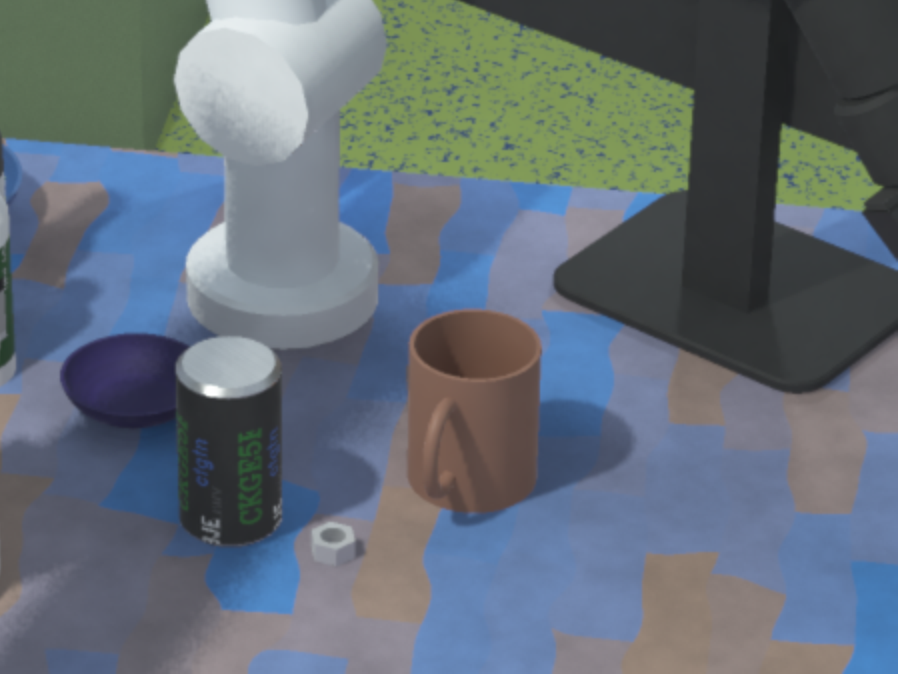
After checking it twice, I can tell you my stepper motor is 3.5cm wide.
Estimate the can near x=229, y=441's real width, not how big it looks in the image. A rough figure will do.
Something like 6cm.
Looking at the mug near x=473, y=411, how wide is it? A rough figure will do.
Something like 8cm.
